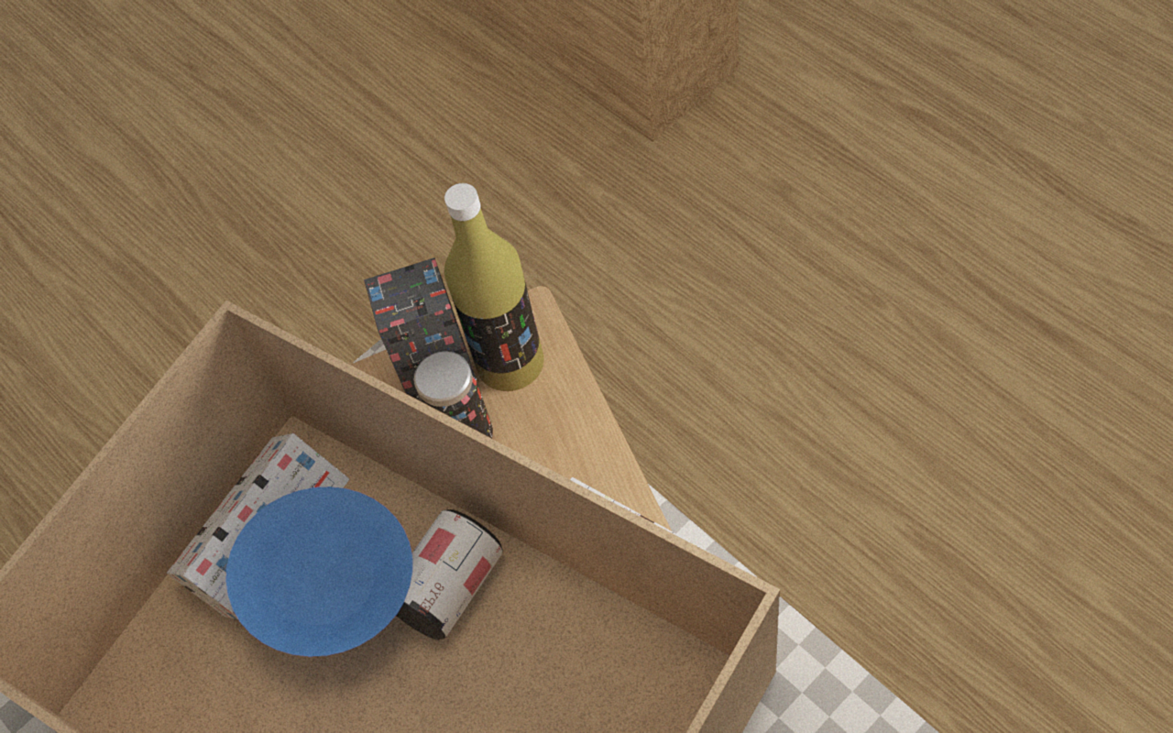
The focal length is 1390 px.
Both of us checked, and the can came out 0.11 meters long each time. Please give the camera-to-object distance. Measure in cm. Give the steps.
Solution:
True size ≈ 11.0 cm, as given
Endpoints: (408, 625), (477, 522)
Size in pixels = √((477 − 408)² + (625 − 522)²) = 124 px
Distance = focal length × true size / size in pixels = 1390 × 11.0 / 124 = 123.3 cm
